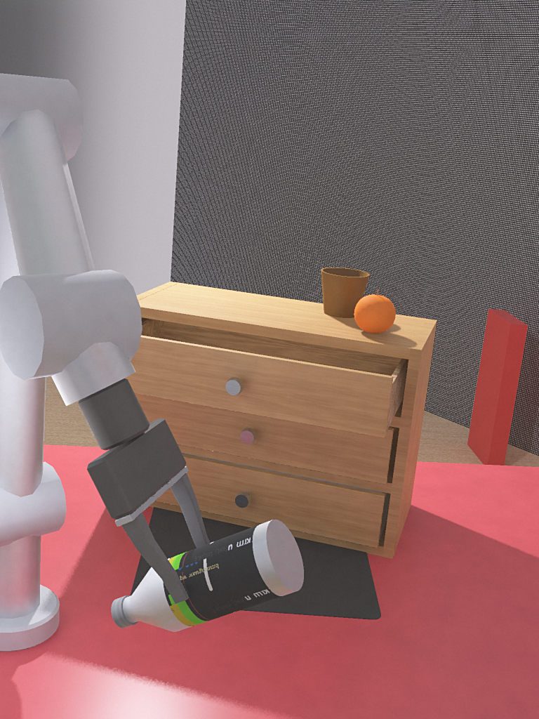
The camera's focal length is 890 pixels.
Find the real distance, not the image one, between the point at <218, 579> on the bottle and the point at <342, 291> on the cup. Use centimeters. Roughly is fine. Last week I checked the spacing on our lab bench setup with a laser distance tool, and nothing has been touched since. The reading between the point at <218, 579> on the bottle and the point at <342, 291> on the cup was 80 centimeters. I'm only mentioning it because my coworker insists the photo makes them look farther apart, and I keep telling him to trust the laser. 80 centimeters
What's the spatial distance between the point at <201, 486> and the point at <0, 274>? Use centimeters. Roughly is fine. 63 centimeters
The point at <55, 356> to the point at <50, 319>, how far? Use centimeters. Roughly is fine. 3 centimeters
